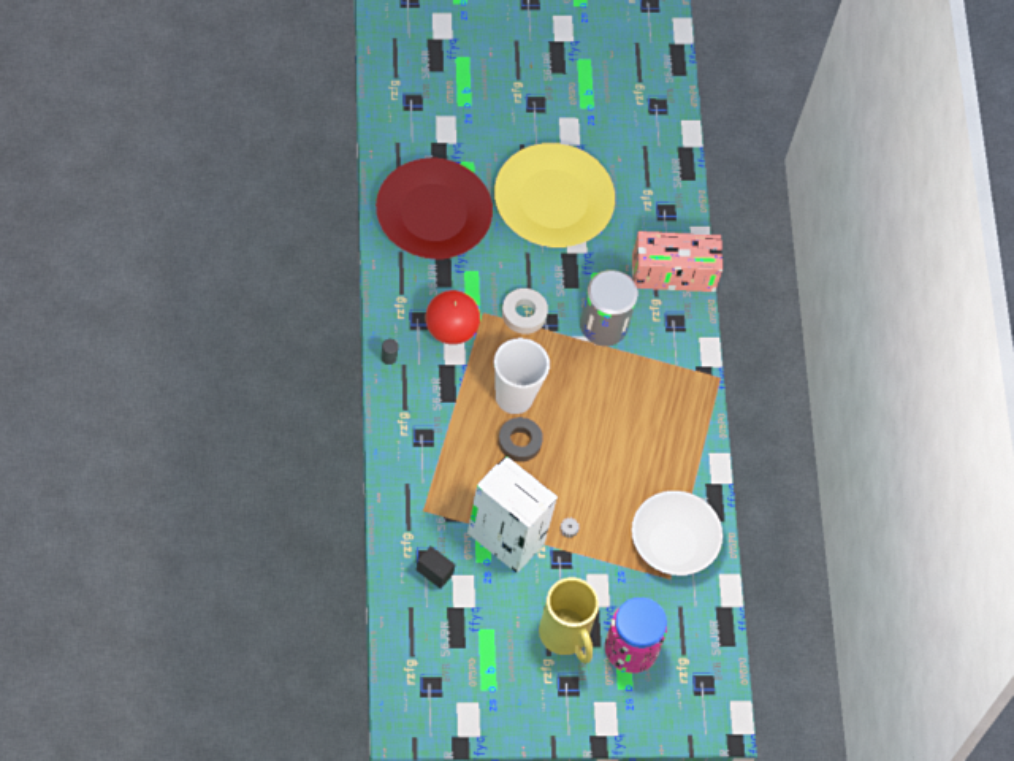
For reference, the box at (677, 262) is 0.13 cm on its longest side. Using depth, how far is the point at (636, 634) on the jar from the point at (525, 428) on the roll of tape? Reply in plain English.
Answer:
approx 0.39m
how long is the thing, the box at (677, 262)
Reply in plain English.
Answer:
That 0.13 cm doesn't fit this picture. I'd estimate 0.13m.
